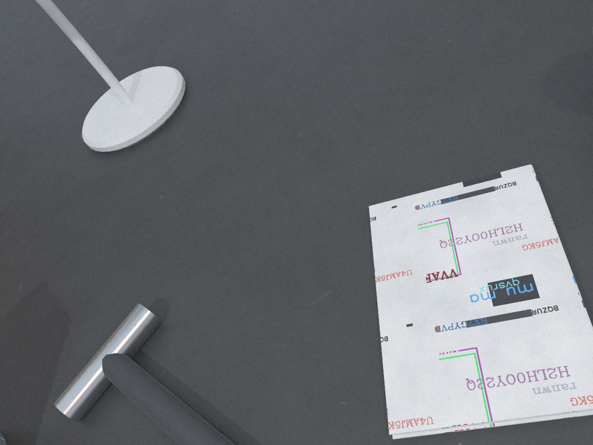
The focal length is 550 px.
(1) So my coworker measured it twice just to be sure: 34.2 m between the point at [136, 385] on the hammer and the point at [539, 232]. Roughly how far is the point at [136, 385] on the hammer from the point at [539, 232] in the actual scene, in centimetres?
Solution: That 34.2 m doesn't fit this picture. I'd estimate 34.2 cm.
